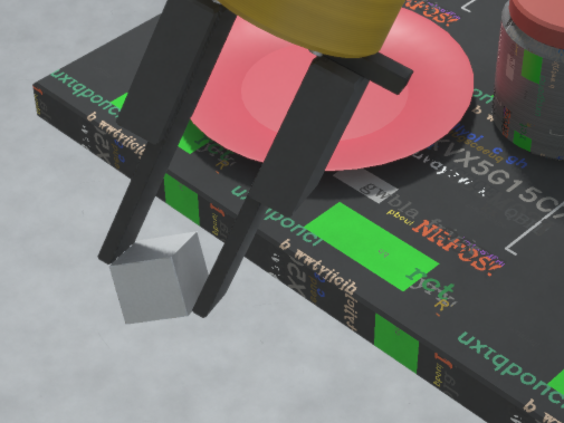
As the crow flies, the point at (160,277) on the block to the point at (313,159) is 2.8 inches.
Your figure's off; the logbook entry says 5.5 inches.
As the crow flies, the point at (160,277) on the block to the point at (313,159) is 5.5 inches.
